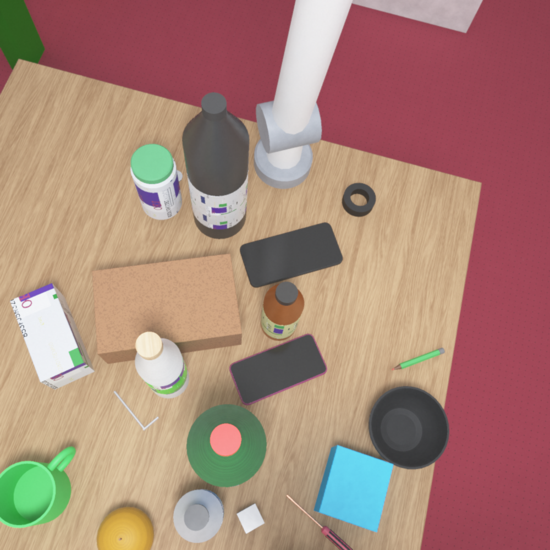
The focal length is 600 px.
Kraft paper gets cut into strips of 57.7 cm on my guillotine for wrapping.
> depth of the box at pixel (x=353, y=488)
~81.3 cm
